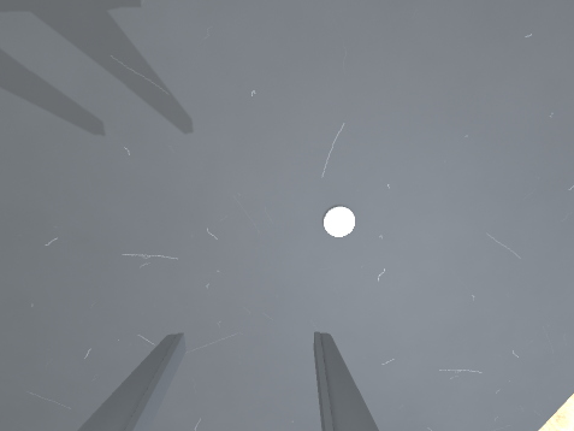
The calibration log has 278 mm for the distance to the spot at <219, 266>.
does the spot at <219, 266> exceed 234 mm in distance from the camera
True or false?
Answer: True.
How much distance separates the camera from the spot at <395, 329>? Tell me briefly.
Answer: The distance between the lens and the spot at <395, 329> is 304 mm.
